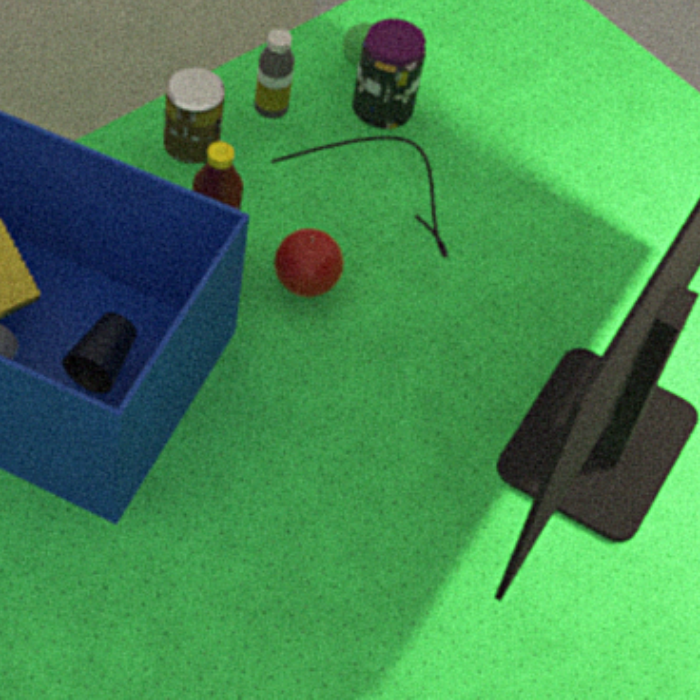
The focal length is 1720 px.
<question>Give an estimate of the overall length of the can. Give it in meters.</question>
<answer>0.12</answer>
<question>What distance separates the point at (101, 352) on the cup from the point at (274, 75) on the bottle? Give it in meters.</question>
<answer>0.48</answer>
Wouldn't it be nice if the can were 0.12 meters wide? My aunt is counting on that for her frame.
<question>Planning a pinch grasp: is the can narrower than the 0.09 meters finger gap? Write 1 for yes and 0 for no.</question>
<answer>1</answer>
